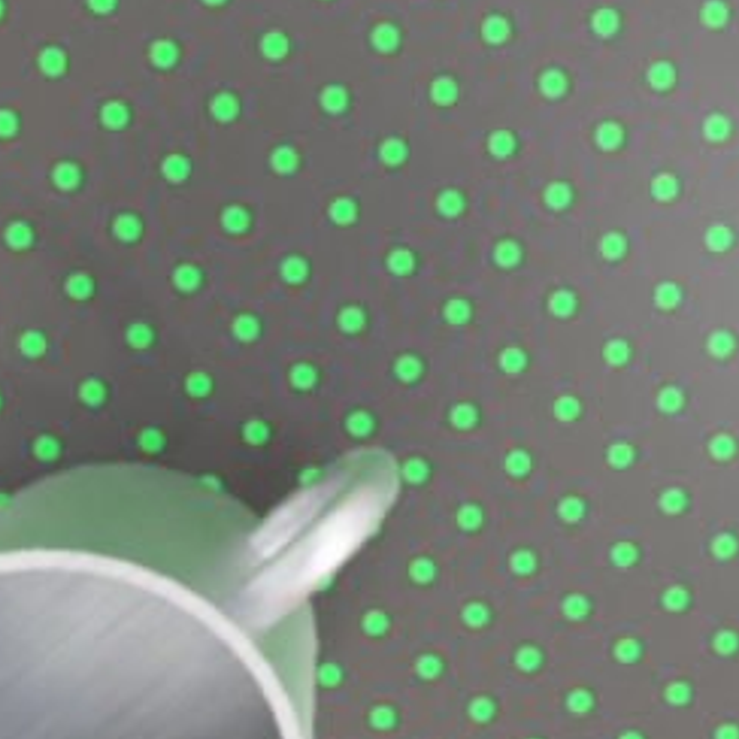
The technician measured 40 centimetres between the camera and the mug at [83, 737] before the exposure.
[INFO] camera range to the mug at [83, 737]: 40 centimetres
